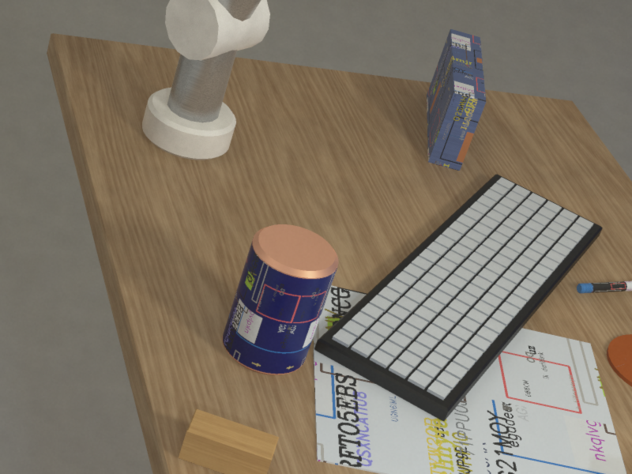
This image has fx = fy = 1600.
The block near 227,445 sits 4 ft from the camera.
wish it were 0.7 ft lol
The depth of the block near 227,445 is 4 ft.
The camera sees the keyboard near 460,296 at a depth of 5 ft.
